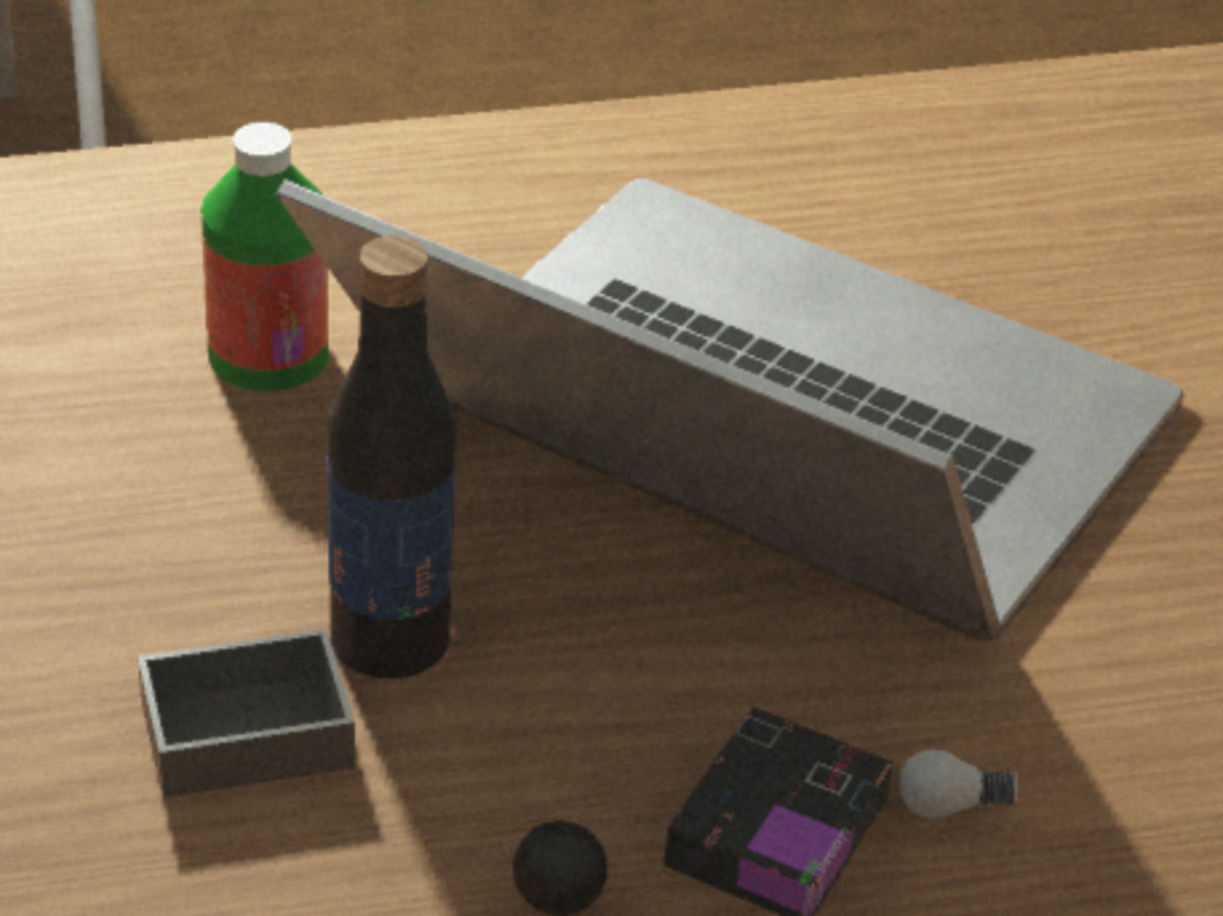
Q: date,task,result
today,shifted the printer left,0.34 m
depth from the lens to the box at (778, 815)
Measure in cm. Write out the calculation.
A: True size ≈ 7.6 cm
Edges: (700, 780), (854, 846)
Apparent size = √((854 − 700)² + (846 − 780)²) = 168 px
Focal length ≈ 2730 px
Depth = focal length × true size / apparent size = 2730 × 7.6 / 168 = 123.5 cm
